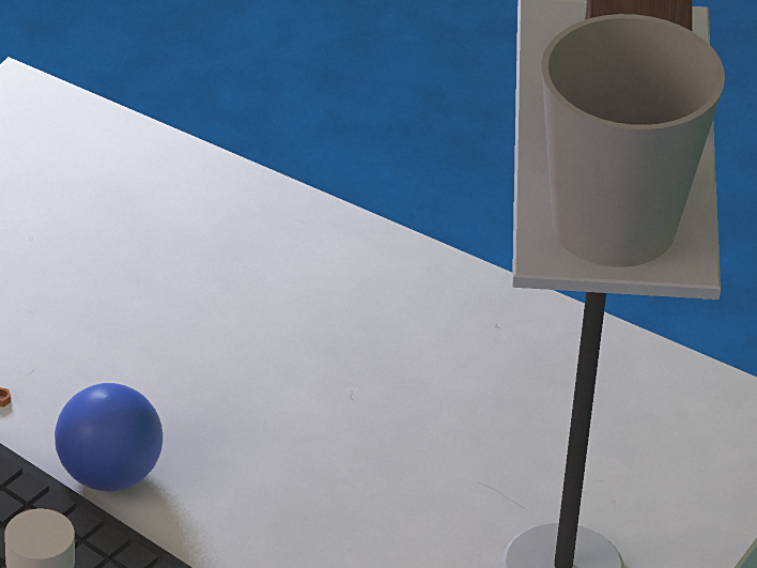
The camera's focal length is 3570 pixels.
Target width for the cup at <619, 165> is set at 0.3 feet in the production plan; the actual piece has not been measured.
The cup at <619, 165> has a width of 0.2 feet.
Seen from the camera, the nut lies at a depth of 6.3 feet.
